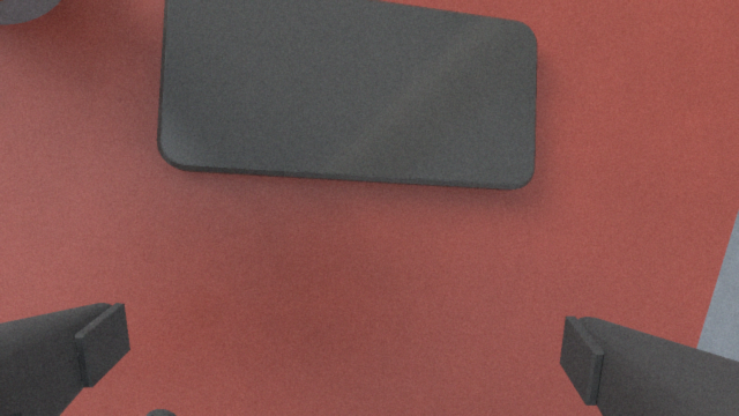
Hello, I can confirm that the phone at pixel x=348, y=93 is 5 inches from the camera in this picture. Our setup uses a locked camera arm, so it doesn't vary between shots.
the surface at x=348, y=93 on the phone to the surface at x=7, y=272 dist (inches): 4
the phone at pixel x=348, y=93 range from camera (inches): 5
